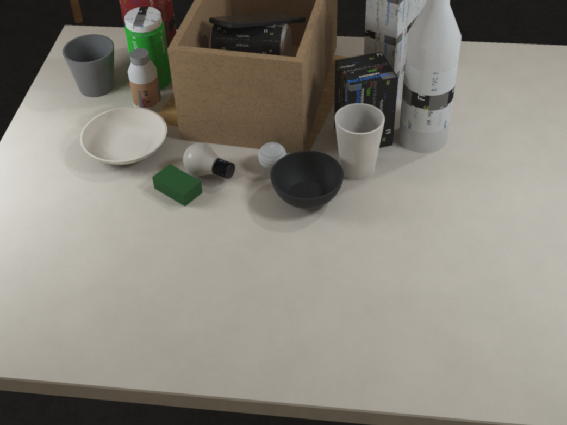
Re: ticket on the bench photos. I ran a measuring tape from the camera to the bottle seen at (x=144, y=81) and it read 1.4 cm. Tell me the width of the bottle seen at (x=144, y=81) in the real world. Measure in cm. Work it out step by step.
1.4 cm can't be right, so I'll go by the picture.
Distance from the camera: about 136.5 cm
Opposite edges: (130, 83), (158, 78)
Apparent size = sqrt((158 - 130)^2 + (83 - 78)^2) = 28 px
Focal length: about 850 px
Physical size = distance from the camera * apparent size / focal length = 136.5 * 28 / 850 = 4.5 cm
